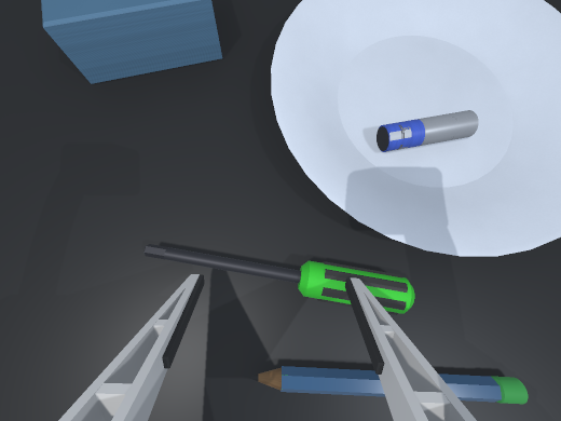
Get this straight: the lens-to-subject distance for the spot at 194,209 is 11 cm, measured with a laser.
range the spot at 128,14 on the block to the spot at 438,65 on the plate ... 14 cm
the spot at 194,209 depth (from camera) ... 11 cm
